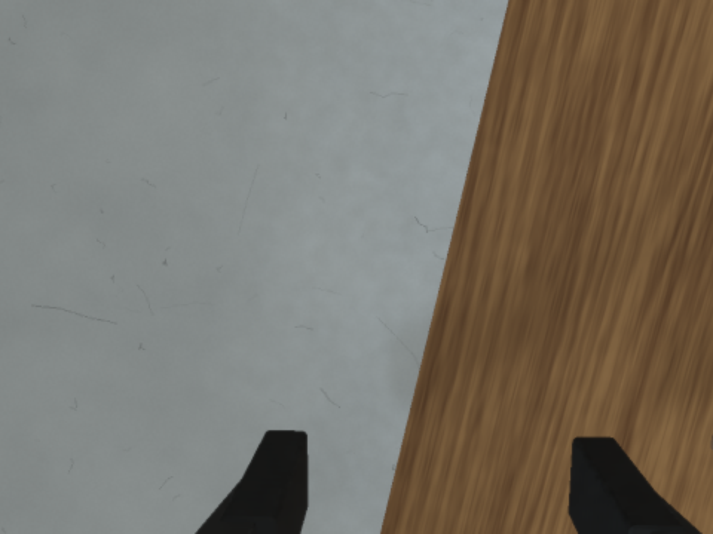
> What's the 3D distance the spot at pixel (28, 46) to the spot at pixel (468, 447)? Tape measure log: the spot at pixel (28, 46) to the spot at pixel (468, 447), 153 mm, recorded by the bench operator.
153 mm
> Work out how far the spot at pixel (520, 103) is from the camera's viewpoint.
164 mm
